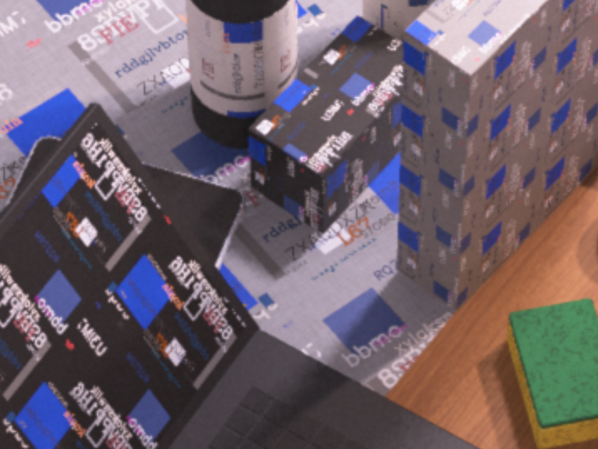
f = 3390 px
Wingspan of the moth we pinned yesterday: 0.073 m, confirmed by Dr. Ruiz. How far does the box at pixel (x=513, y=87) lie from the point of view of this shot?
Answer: 2.15 m
